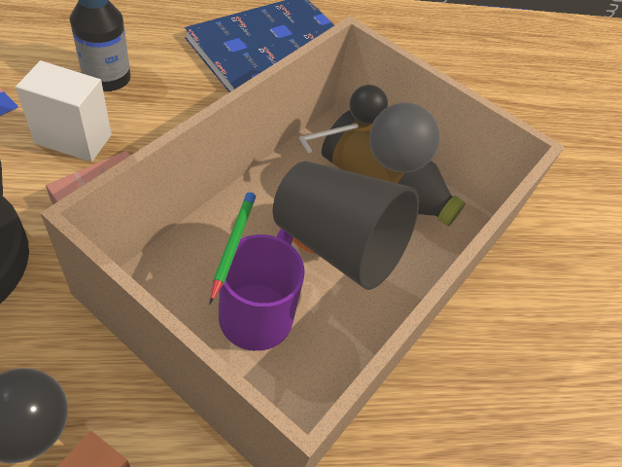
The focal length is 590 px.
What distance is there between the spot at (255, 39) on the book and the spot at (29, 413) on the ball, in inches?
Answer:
20.5
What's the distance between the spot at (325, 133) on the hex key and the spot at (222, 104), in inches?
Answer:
4.8
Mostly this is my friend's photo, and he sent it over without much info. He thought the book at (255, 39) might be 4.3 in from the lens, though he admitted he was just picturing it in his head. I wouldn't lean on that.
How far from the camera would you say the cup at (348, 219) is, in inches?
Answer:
17
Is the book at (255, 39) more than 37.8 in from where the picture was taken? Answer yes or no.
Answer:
no
